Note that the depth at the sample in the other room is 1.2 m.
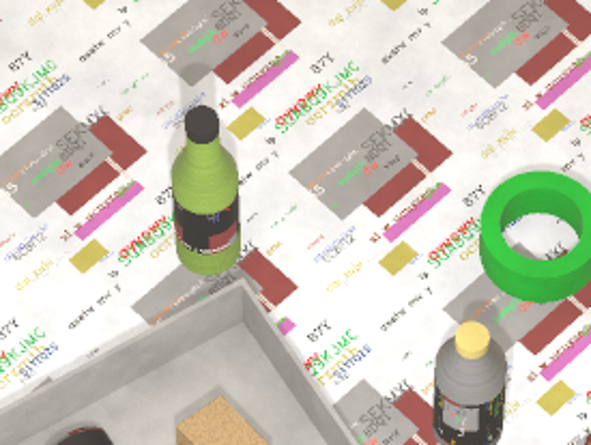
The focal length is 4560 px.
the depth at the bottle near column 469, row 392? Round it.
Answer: 4 m
